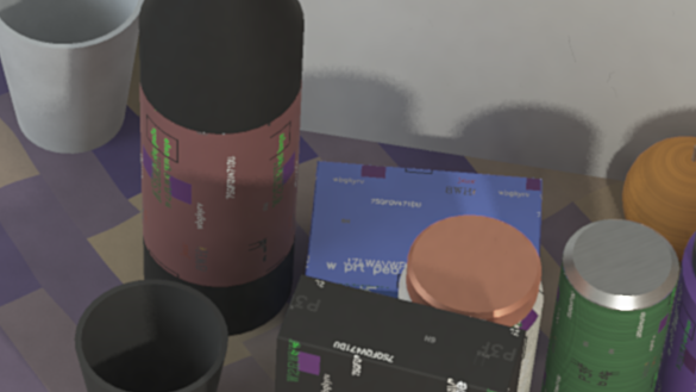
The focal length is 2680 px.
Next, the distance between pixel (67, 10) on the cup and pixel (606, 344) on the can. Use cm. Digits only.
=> 37.4
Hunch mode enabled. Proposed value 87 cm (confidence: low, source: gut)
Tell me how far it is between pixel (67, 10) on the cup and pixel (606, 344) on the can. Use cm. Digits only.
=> 37.4
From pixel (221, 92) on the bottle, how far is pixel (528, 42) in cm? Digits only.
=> 21.4
